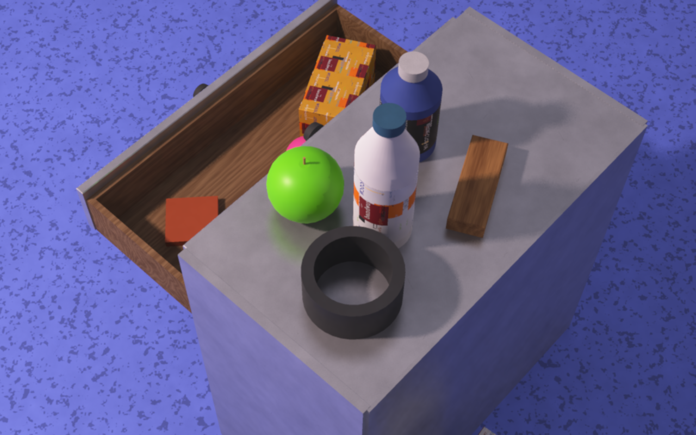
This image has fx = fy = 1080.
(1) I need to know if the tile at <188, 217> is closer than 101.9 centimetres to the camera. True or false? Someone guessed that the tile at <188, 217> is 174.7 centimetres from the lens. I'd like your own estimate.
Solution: false
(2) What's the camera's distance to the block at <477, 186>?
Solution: 112.1 centimetres
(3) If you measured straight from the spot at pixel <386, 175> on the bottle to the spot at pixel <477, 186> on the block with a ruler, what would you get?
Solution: 16.3 centimetres
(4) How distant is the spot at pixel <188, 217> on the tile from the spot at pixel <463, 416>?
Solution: 43 centimetres
